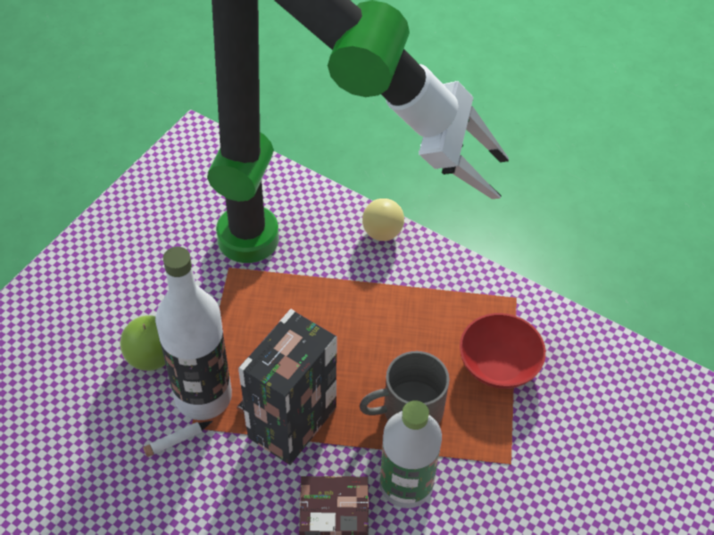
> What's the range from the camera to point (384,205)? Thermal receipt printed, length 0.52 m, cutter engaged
1.54 m.
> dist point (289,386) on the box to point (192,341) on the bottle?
0.13 m.
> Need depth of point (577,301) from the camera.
2.62 m.
